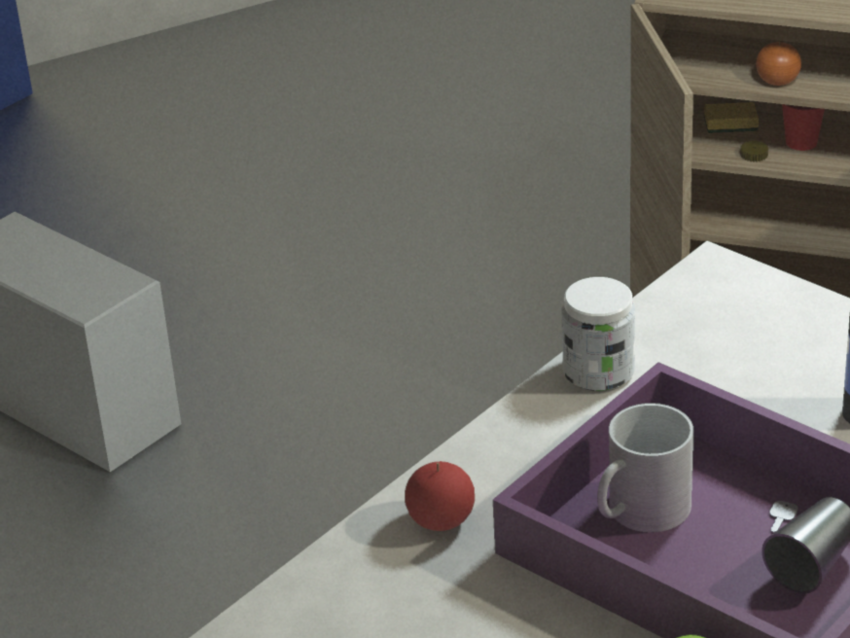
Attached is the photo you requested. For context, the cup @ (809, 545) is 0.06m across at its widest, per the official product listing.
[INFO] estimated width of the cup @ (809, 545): 0.06m.
